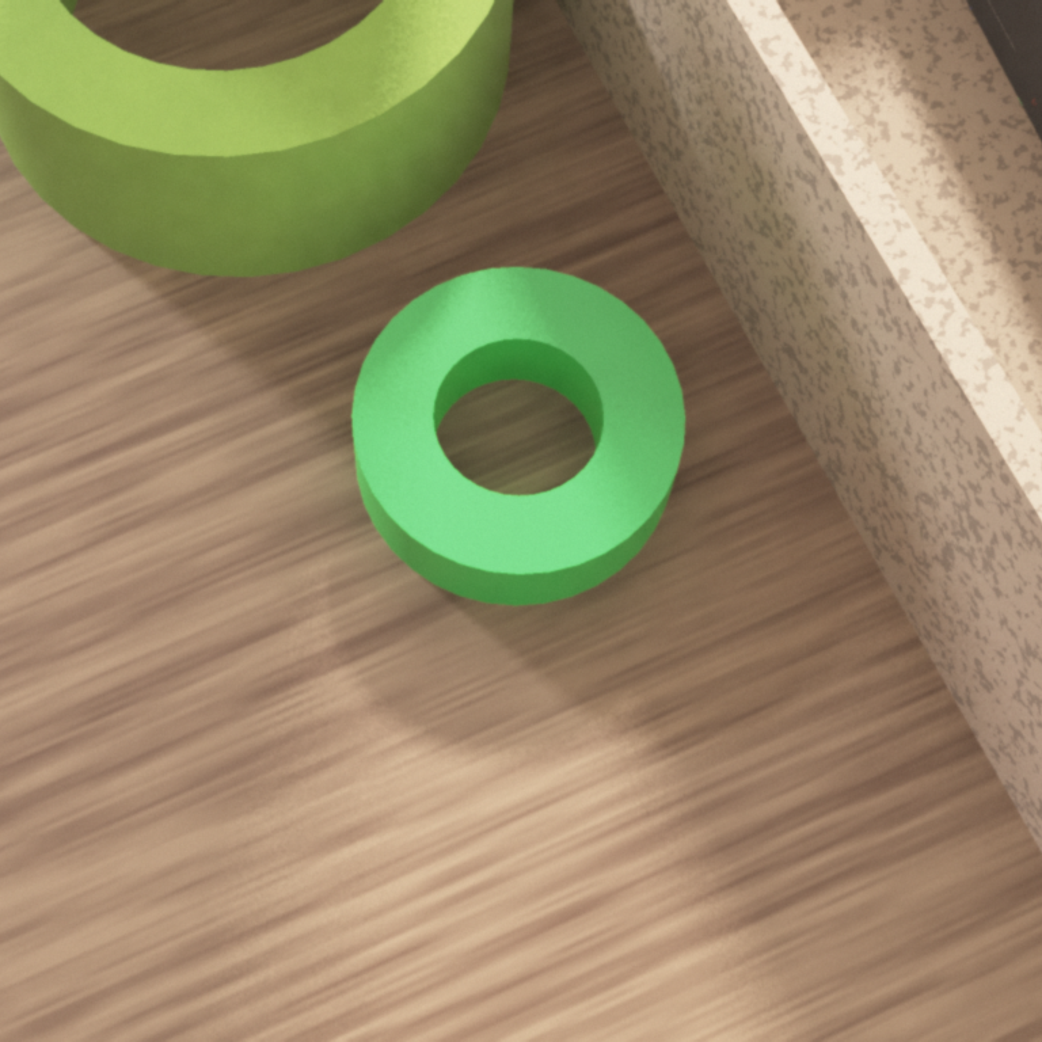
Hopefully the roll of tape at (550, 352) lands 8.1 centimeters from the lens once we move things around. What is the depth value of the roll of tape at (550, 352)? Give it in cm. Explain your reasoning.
Real size ≈ 6.1 cm
Edge pixels: (354, 436), (683, 436)
Size in pixels = 683 - 354 = 329 px
Focal length ≈ 2060 px
Depth = focal length · real size / size in pixels = 2060 · 6.1 / 329 = 38.2 cm
